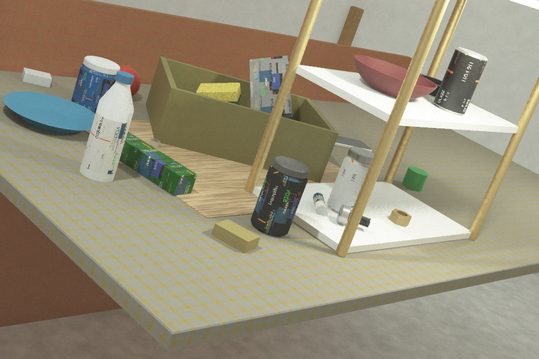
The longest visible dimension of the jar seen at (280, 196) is 14 centimetres.
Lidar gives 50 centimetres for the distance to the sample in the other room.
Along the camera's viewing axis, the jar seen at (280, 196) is 147 centimetres out.
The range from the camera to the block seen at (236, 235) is 139 centimetres.
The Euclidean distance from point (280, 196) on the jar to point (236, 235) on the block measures 12 centimetres.
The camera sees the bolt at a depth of 161 centimetres.
